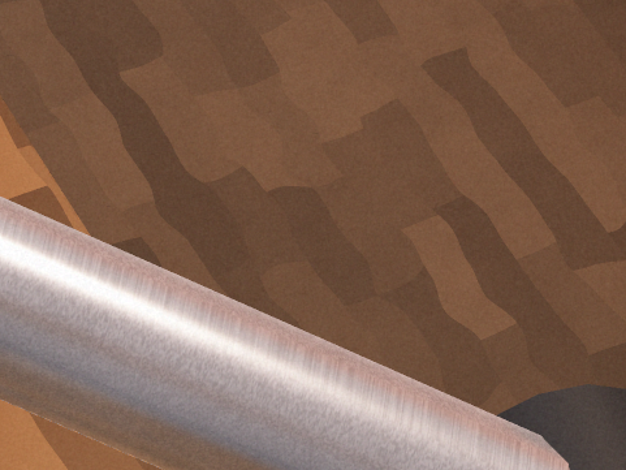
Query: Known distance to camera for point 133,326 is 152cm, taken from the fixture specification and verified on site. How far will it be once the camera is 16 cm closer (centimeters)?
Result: 136
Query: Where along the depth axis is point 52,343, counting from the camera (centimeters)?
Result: 151.1
